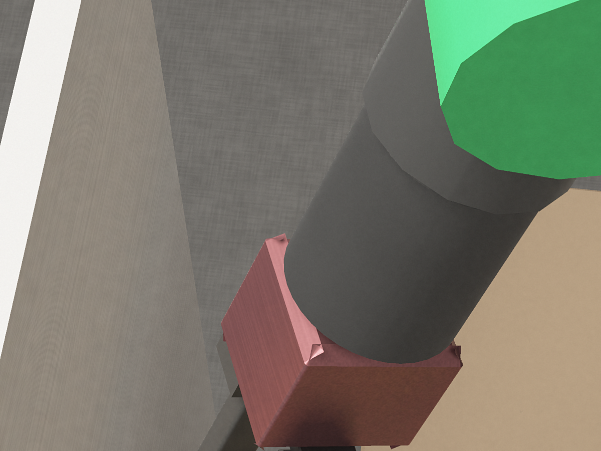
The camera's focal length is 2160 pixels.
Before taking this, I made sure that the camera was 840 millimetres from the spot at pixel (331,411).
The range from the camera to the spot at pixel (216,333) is 2588 millimetres.
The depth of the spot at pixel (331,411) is 840 millimetres.
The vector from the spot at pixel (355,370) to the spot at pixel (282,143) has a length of 1901 millimetres.
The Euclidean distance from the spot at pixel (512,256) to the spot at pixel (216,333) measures 1110 millimetres.
